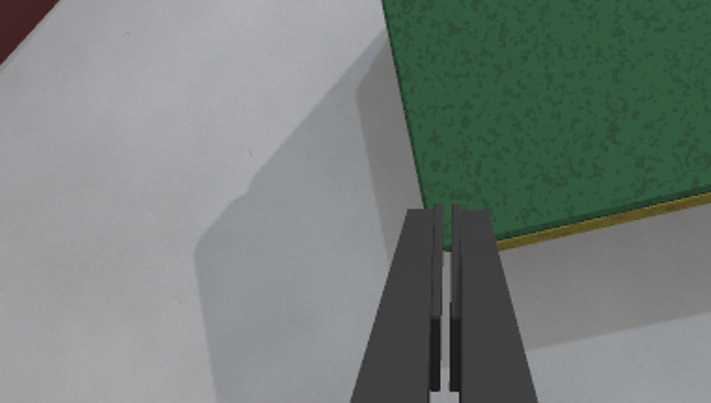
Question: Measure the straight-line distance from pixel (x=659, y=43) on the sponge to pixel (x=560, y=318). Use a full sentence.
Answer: Pixel (x=659, y=43) on the sponge and pixel (x=560, y=318) are 67 millimetres apart.

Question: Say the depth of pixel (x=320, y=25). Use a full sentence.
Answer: The z-distance from the camera to pixel (x=320, y=25) is 269 millimetres.

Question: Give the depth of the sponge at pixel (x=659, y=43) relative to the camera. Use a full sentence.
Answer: The z-distance from the camera to the sponge at pixel (x=659, y=43) is 213 millimetres.

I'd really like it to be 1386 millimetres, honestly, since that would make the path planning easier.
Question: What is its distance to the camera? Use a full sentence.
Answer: The sponge at pixel (x=659, y=43) is at a depth of 213 millimetres.

